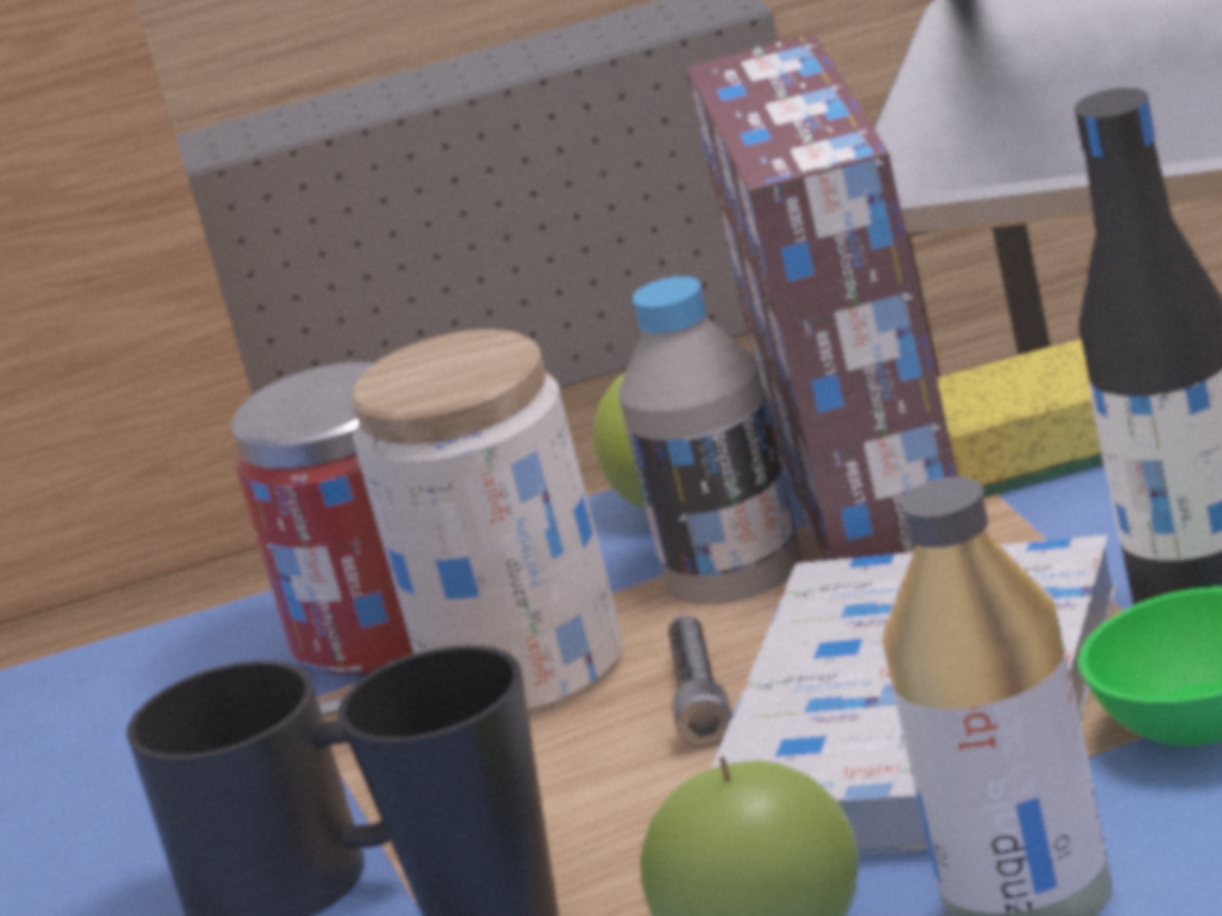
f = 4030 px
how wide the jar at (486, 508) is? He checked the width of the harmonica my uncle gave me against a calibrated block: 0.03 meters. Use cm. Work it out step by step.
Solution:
Depth ≈ 171.7 cm
Endpoints: (385, 551), (586, 498)
Apparent size = √((586 − 385)² + (551 − 498)²) = 208 px
Real size = depth × apparent size / focal length = 171.7 × 208 / 4030 = 8.9 cm
